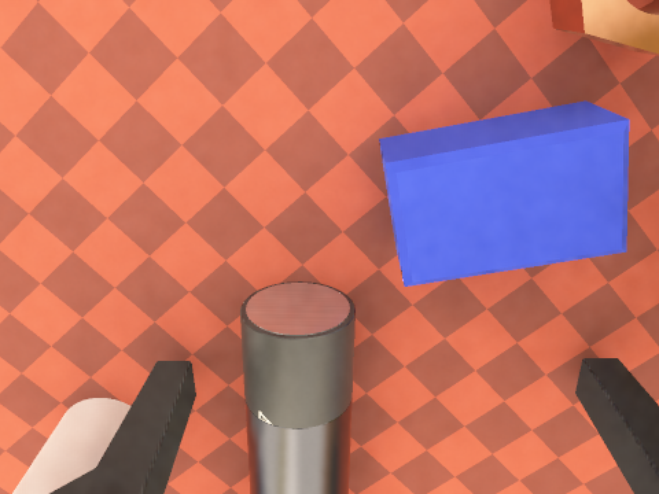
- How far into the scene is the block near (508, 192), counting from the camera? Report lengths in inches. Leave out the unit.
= 3.4
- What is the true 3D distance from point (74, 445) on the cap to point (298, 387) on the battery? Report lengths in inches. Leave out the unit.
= 2
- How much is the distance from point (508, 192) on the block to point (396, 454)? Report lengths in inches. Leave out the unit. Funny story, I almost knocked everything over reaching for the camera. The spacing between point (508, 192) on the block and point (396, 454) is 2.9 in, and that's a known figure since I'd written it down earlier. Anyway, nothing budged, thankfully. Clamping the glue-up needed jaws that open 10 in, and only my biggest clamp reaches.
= 2.9
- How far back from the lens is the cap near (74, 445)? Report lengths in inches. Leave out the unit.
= 4.5
